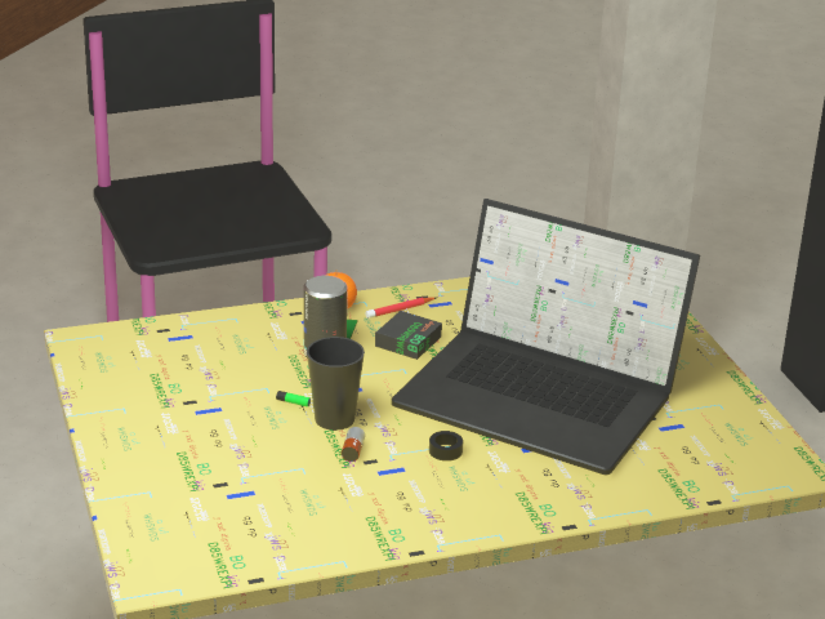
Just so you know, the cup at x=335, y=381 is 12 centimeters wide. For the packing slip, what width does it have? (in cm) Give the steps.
Real size = 12.0 cm (from the question)
No estimate is needed, so the answer is 12.0 cm.
